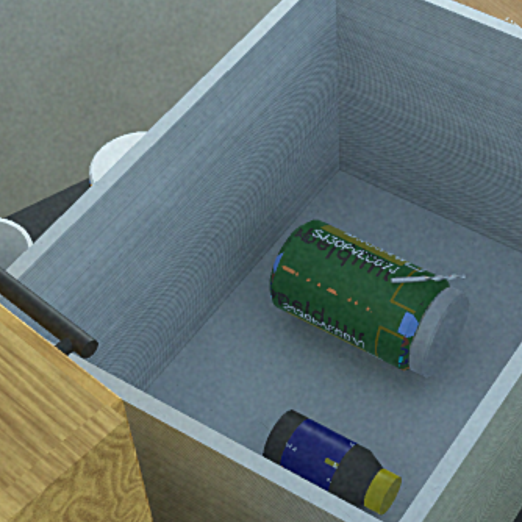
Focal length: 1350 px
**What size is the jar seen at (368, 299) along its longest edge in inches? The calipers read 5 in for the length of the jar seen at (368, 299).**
5 in

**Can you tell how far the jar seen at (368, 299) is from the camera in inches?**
33 in

